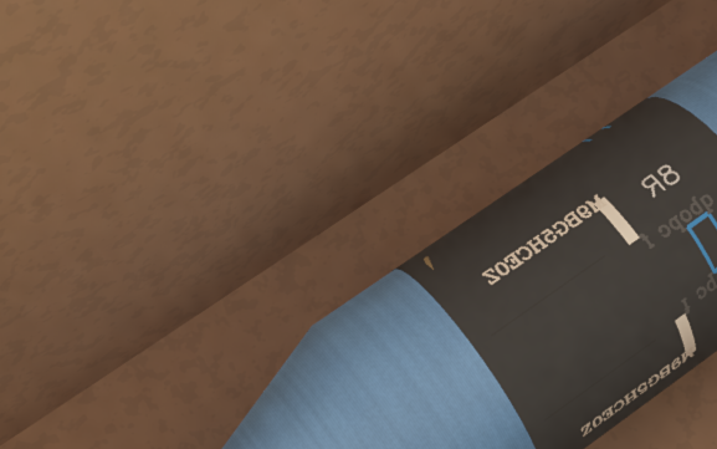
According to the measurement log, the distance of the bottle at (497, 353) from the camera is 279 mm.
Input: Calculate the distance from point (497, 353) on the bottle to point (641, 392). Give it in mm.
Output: 33 mm.
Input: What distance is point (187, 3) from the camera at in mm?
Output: 236 mm.
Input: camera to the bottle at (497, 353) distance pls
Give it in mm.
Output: 279 mm.
